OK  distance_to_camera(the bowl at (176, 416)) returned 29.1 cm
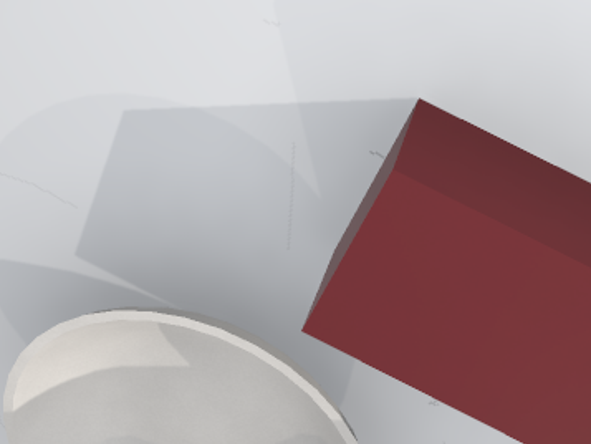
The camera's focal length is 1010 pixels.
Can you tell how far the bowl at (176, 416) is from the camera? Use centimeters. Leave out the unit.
29.1

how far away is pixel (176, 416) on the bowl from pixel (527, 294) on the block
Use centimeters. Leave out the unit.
12.6

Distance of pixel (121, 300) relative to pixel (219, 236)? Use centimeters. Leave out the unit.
4

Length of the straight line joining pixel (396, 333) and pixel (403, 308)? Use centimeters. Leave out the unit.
0.7

